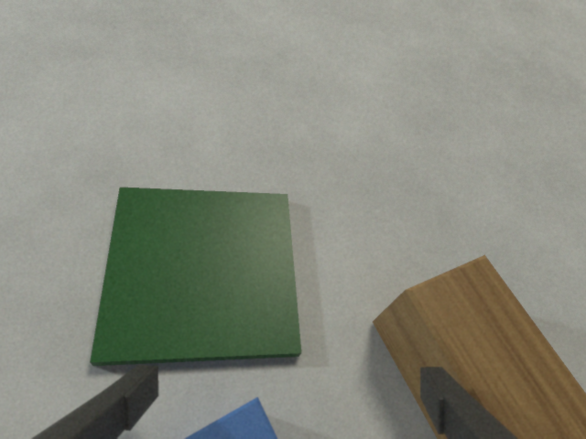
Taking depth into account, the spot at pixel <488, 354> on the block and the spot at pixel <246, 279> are 8.8 centimetres apart.
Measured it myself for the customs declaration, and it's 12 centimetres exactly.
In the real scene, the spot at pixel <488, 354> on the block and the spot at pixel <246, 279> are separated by 12 centimetres, point to point.
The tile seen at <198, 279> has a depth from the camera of 21.6 centimetres.
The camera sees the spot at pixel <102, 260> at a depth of 22 centimetres.
